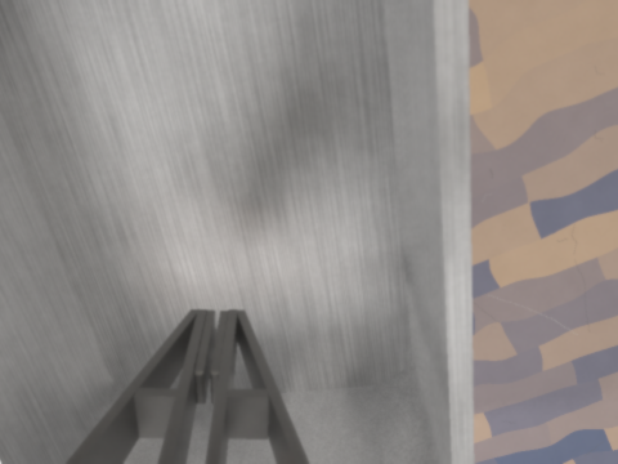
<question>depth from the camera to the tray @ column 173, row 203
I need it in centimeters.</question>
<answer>Roughly 11.7 cm from the viewpoint.</answer>
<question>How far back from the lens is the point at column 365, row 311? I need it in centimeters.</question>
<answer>Approximately 13 cm.</answer>
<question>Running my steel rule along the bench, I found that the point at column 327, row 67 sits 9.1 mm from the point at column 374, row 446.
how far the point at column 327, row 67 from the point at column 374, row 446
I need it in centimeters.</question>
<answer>About 9.1 cm, going by the photo. Is 9.1 mm a typo?</answer>
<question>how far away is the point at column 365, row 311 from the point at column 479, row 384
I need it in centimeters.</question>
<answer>4.4 cm</answer>
